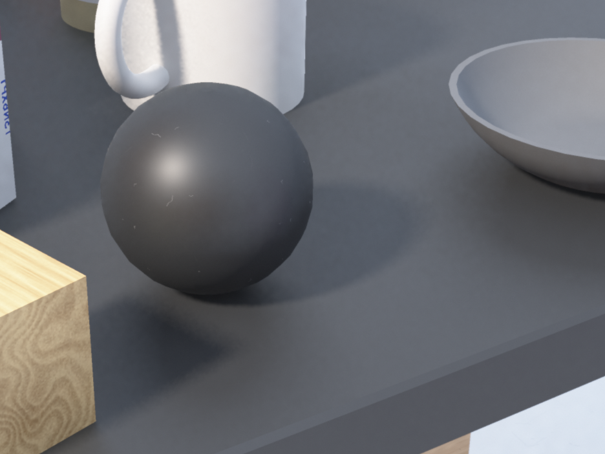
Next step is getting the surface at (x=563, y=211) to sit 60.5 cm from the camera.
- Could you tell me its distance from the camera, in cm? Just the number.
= 47.4
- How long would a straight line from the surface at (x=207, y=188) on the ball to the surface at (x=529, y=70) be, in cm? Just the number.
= 21.5
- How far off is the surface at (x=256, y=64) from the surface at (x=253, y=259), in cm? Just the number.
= 15.6
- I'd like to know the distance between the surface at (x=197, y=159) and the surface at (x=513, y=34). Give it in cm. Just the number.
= 30.3
